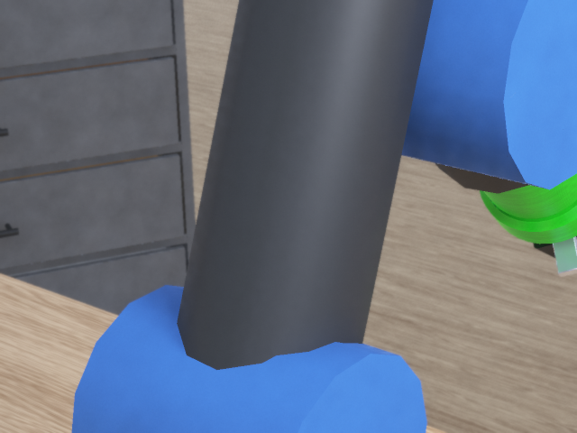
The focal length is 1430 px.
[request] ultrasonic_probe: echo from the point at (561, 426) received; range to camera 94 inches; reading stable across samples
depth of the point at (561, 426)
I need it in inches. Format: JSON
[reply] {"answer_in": 94}
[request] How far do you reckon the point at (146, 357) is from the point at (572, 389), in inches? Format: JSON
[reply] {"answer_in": 79}
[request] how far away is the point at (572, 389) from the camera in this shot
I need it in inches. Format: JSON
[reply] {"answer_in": 99}
